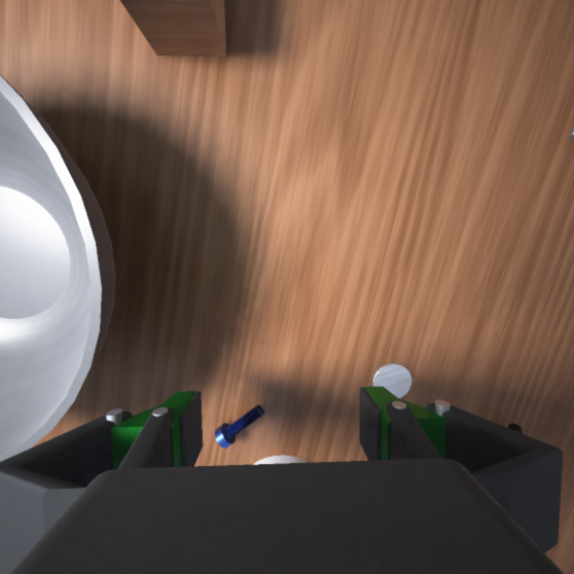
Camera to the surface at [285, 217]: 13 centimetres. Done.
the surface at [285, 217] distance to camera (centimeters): 13
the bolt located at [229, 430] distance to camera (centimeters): 14
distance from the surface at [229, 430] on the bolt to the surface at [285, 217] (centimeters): 12
